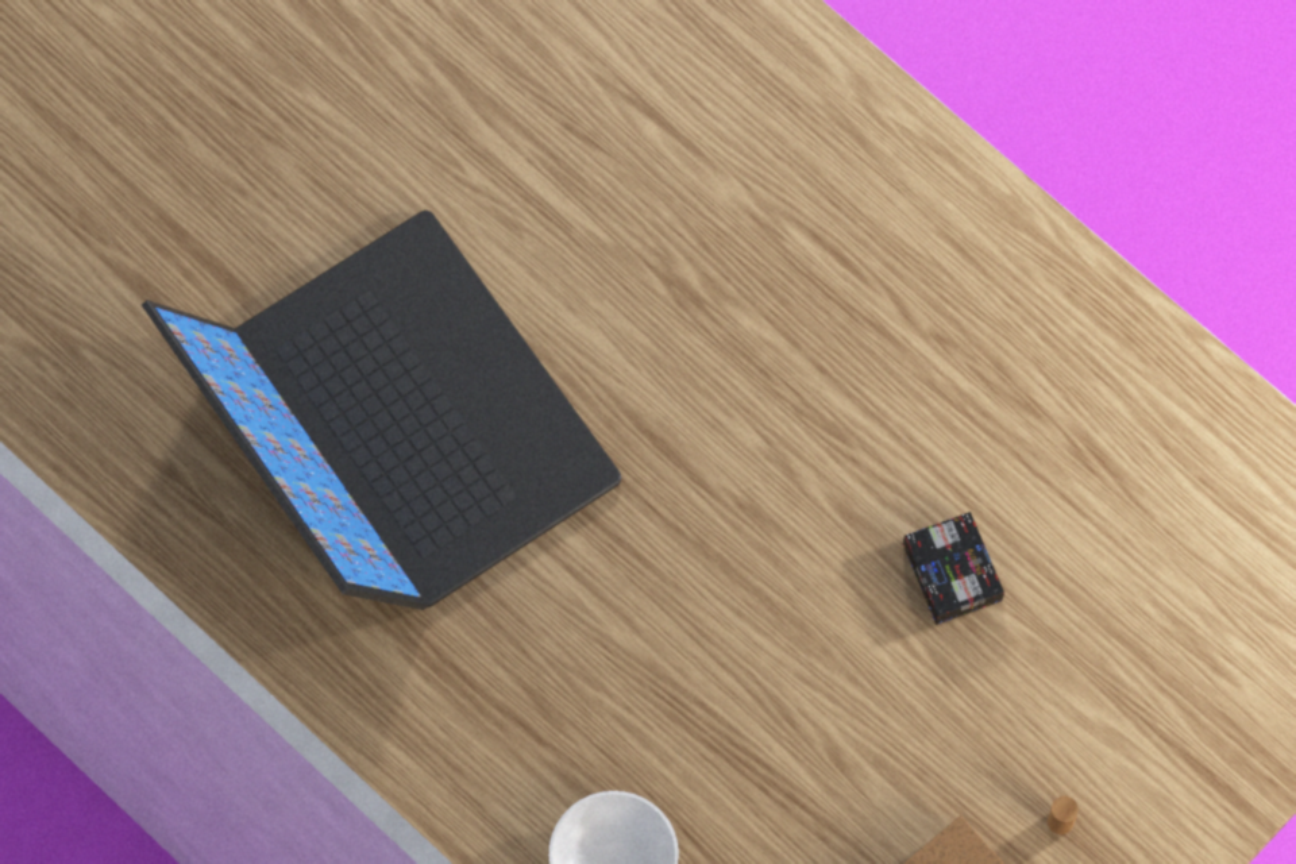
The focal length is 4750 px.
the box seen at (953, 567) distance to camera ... 4.6 meters
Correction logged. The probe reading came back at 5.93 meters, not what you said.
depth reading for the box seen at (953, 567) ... 5.93 meters
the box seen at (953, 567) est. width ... 0.09 meters
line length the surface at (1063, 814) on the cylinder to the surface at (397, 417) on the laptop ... 0.98 meters
